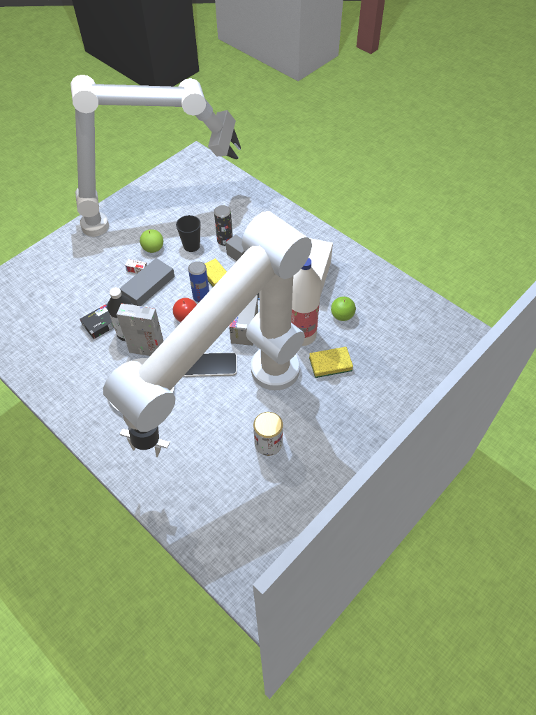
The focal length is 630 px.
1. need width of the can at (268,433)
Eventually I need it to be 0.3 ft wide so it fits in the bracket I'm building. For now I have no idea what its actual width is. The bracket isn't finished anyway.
0.2 ft
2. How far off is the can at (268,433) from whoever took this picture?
5.1 ft
